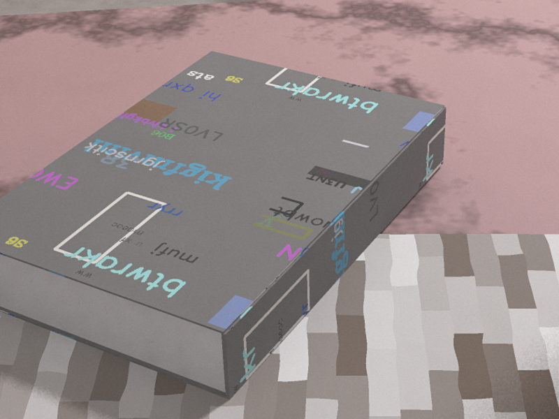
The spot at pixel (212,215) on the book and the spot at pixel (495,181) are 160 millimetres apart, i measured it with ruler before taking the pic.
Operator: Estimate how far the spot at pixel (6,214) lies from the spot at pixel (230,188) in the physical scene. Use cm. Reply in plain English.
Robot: It comes to 9.7 centimetres.
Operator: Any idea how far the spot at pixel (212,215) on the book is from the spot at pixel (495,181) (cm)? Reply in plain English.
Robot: I get 16 centimetres.
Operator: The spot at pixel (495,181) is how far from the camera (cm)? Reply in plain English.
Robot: 58.4 centimetres from the camera.
